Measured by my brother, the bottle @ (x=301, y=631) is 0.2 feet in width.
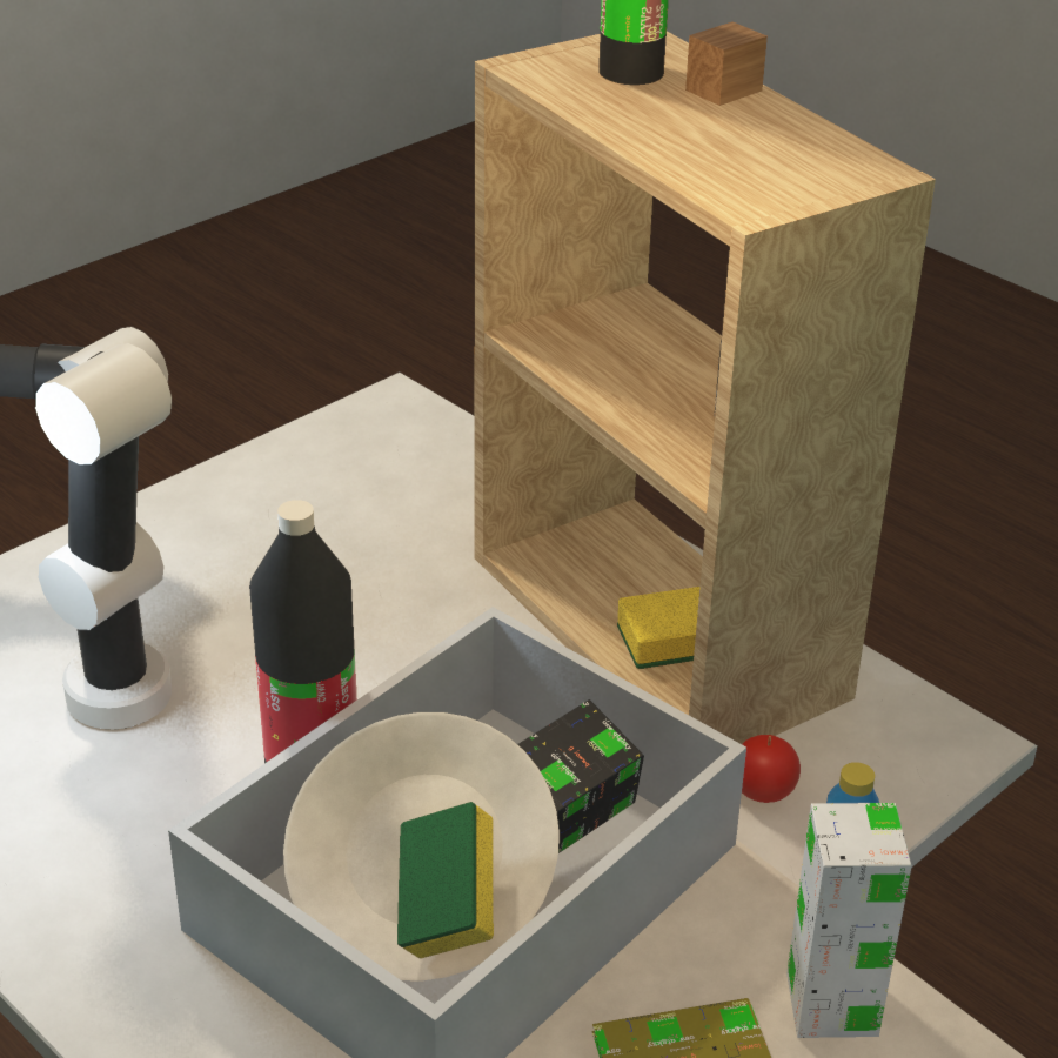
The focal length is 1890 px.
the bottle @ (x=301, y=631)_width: 0.2 feet
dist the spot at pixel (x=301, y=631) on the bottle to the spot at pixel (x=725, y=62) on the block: 1.5 feet
